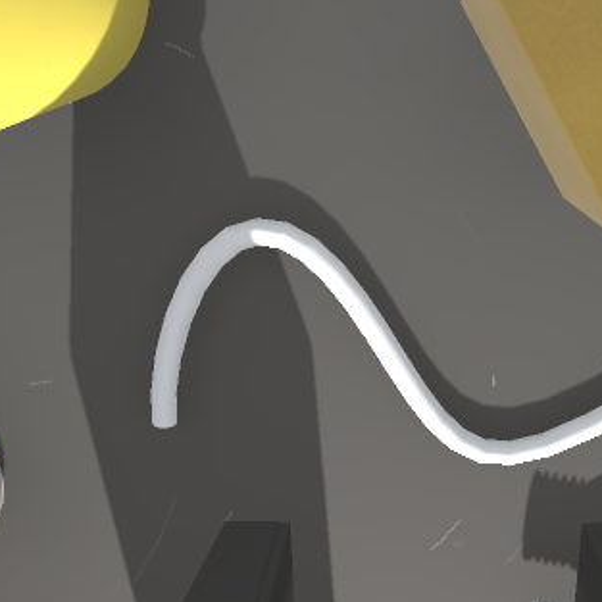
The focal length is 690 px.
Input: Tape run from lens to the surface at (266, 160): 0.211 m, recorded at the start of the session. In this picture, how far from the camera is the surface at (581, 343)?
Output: 0.212 m from the camera.
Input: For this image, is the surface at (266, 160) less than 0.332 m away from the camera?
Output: Yep.
